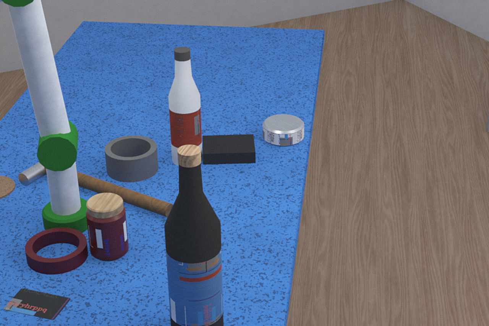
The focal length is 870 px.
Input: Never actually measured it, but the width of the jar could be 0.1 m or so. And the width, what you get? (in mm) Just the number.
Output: 62
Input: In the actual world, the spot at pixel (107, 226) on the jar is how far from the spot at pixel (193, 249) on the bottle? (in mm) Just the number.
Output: 277
